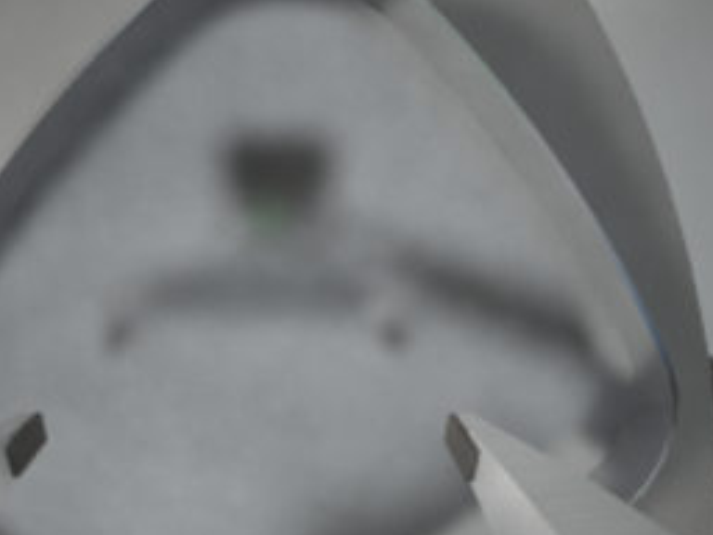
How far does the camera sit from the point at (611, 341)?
0.164 metres.
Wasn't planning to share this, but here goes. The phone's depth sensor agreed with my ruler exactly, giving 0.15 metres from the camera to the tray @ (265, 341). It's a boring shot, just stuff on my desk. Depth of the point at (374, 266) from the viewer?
0.151 metres.
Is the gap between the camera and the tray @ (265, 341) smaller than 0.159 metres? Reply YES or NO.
YES.
